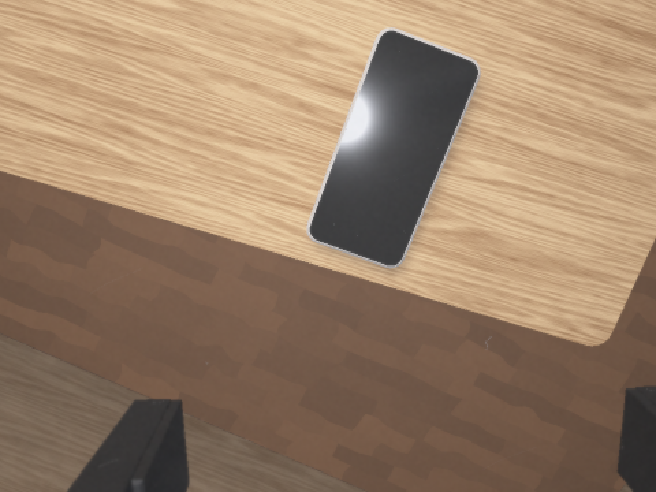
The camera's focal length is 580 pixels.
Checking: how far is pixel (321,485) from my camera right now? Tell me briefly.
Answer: About 1426 mm from the camera.
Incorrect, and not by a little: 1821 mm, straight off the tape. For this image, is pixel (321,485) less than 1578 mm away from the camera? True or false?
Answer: false
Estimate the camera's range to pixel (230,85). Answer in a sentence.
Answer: The depth is 479 mm.
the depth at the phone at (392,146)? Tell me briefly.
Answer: 481 mm.
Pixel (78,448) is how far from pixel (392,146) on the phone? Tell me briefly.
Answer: Straight line: 1690 mm.
